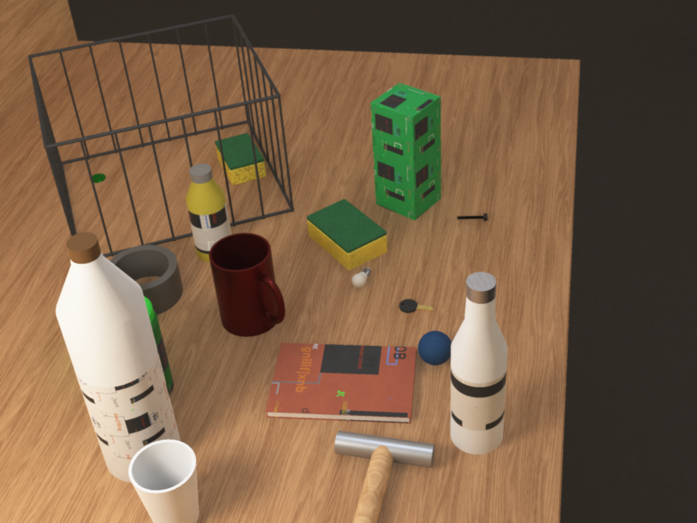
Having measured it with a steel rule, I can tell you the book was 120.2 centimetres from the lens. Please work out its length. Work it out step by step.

Depth ≈ 120.2 cm (given)
Endpoints: (272, 379), (413, 385)
Size in pixels = √((413 - 272)² + (385 - 379)²) = 141 px
Focal length ≈ 990 px
True size = depth · size in pixels / focal length = 120.2 · 141 / 990 = 17.1 cm
